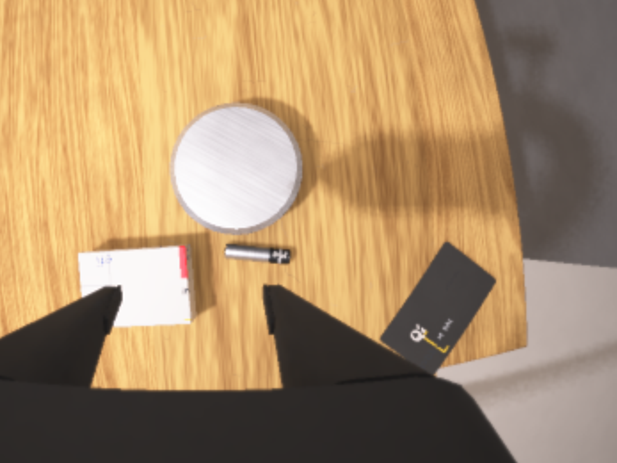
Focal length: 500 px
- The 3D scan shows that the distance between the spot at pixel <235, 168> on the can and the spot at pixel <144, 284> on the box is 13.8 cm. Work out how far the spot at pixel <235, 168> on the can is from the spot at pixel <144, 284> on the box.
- 13.8 cm
